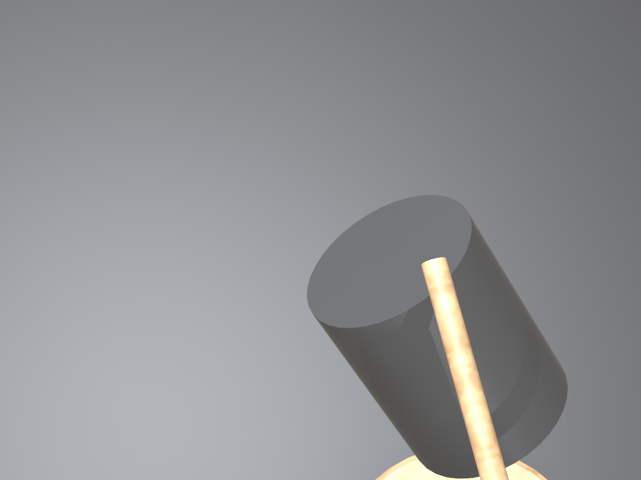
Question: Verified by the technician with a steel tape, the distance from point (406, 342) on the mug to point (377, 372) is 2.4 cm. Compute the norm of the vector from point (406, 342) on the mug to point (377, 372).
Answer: 2.4 cm

